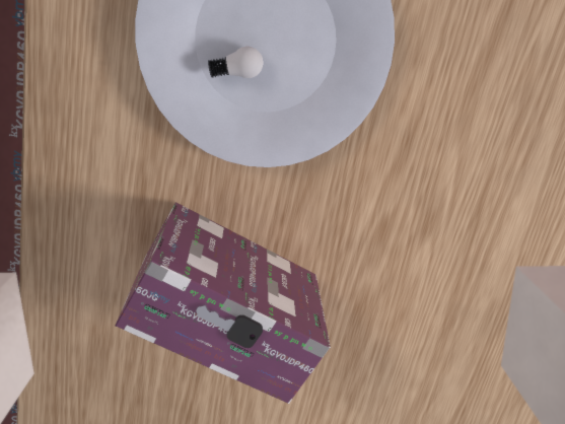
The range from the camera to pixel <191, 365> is 0.45 m.
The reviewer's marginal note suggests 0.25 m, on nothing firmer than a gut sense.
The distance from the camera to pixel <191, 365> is 0.45 m.
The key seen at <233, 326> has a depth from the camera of 0.321 m.
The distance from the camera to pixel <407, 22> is 0.355 m.
